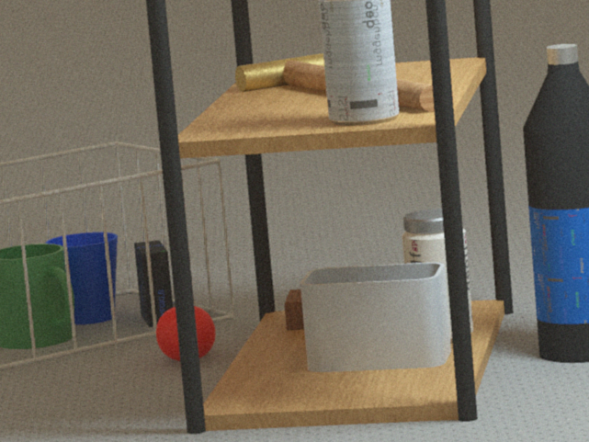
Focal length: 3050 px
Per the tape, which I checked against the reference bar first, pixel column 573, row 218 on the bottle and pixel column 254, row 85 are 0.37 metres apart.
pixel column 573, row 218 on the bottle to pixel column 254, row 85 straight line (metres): 0.37
